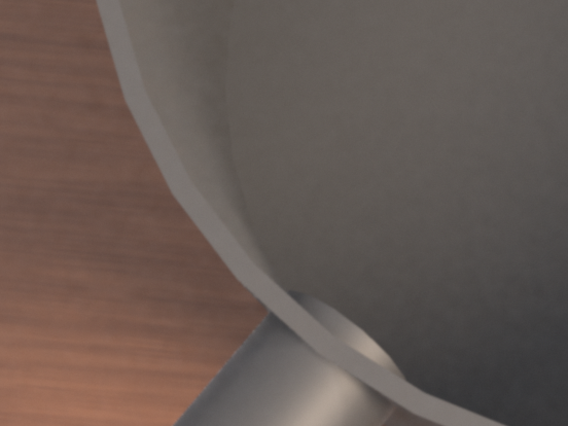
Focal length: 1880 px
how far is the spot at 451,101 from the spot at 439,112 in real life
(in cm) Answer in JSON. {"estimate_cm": 0.3}
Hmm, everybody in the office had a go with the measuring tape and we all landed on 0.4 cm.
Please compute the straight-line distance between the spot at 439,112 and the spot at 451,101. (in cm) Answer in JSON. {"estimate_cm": 0.4}
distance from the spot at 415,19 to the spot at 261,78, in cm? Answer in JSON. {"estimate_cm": 4.1}
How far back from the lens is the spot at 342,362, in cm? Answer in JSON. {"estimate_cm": 32.7}
